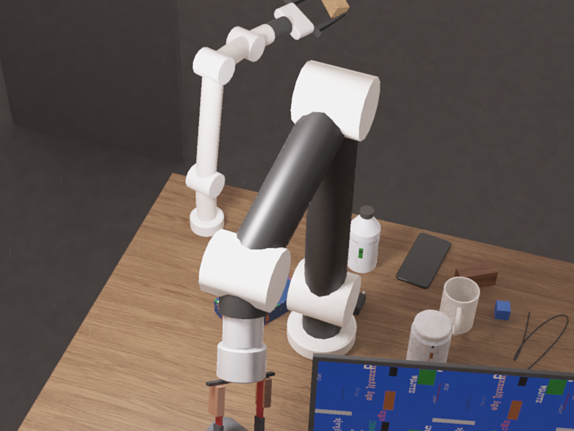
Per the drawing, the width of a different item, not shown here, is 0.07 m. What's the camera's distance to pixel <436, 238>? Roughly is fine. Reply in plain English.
In camera coordinates, pixel <436, 238> has a depth of 2.3 m.
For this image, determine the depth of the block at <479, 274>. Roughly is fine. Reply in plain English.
The range from the camera to the block at <479, 274> is 2.2 m.
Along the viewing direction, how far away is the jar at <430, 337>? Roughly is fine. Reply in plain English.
The jar at <430, 337> is at a depth of 2 m.
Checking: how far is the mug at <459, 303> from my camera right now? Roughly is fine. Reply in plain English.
The mug at <459, 303> has a depth from the camera of 2.1 m.
